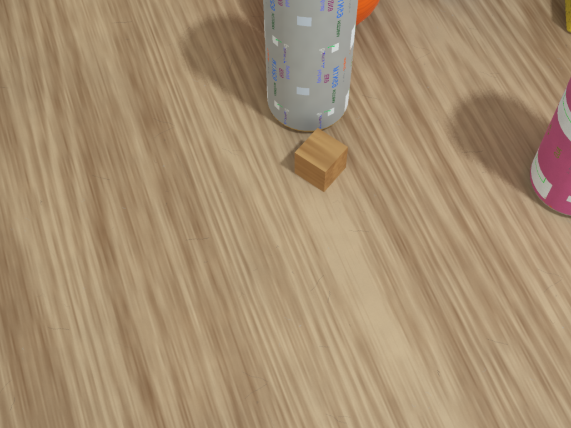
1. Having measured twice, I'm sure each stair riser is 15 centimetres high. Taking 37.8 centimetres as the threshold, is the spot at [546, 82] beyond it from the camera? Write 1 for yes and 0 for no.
1
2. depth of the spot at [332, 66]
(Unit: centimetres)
48.5
